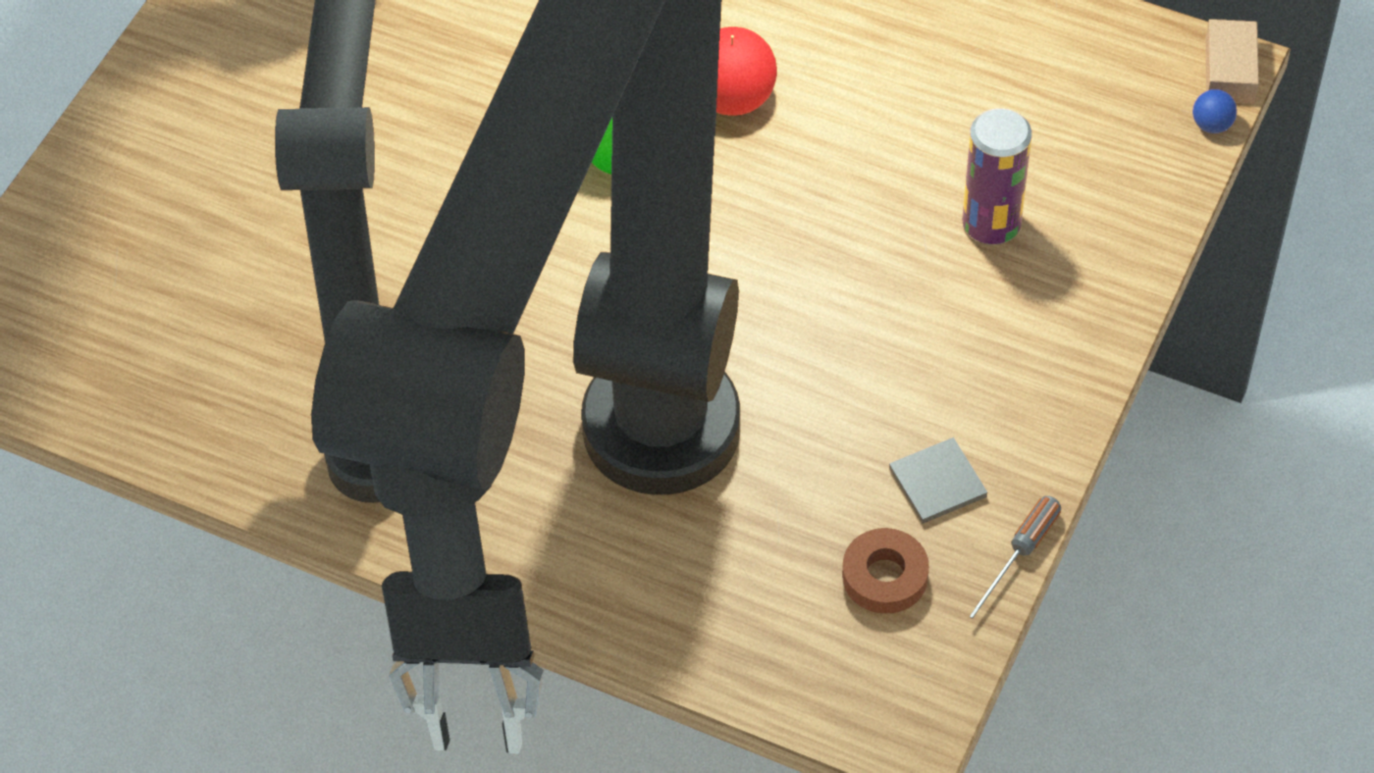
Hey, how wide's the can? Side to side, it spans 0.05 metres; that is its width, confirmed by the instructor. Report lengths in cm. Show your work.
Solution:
True size: about 5.0 cm (your figure)
Answer: 5.0 cm
